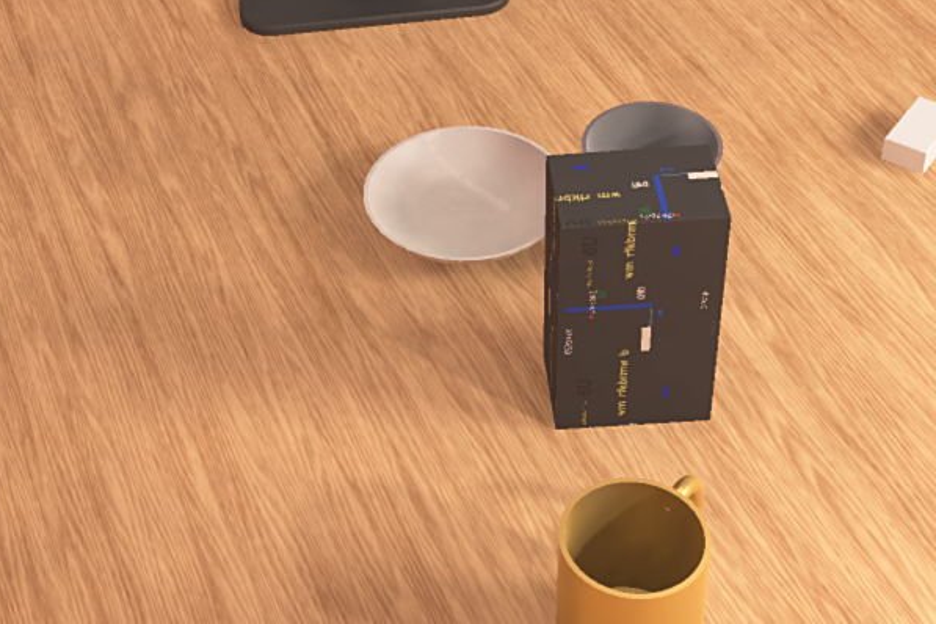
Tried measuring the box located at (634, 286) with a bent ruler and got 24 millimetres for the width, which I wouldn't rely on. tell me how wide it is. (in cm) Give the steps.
Depth ≈ 102.7 cm
Opposite edges: (544, 285), (722, 288)
Size in pixels = sqrt((722 - 544)^2 + (288 - 285)^2) = 178 px
Focal length ≈ 1780 px
Real size = depth * size in pixels / focal length = 102.7 * 178 / 1780 = 10.3 cm
